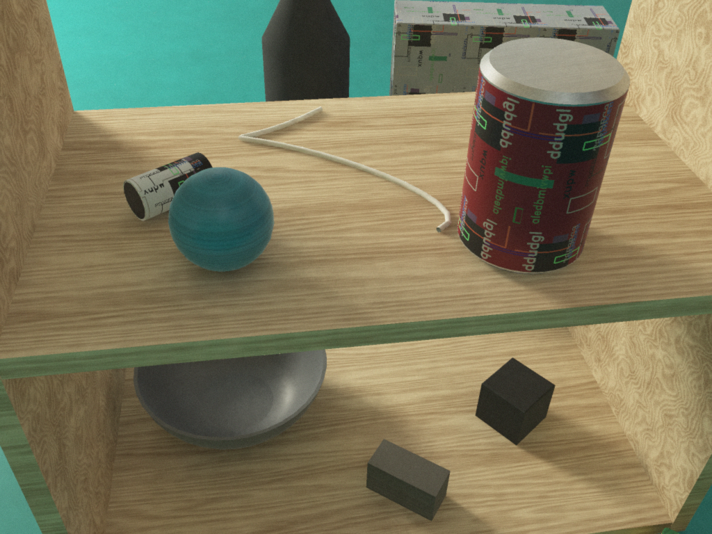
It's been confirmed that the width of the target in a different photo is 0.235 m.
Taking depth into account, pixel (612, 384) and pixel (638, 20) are 0.304 m apart.
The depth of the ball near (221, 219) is 0.36 m.
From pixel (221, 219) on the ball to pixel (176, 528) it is 0.291 m.
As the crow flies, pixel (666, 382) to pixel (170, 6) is 1.225 m.
